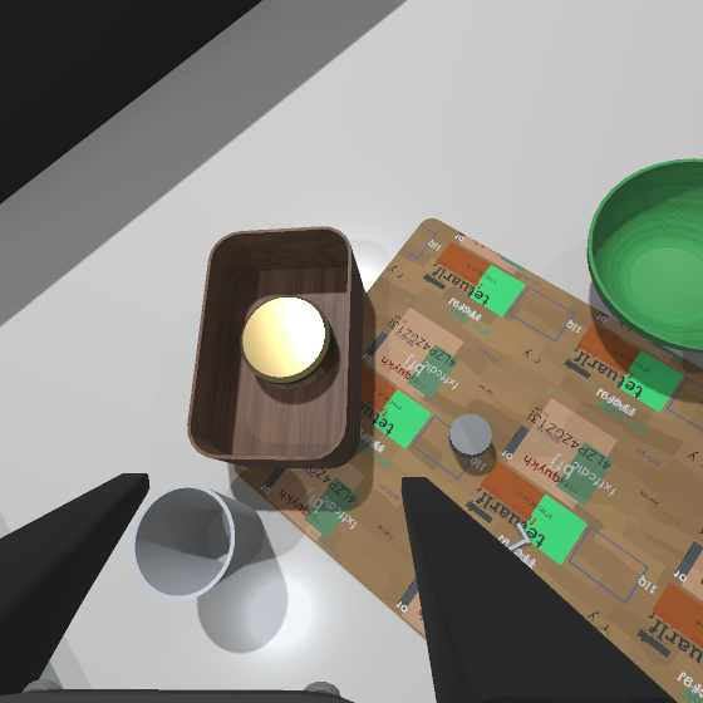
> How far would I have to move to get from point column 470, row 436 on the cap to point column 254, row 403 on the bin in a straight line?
0.203 meters
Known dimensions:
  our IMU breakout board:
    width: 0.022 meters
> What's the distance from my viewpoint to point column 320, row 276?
0.516 meters
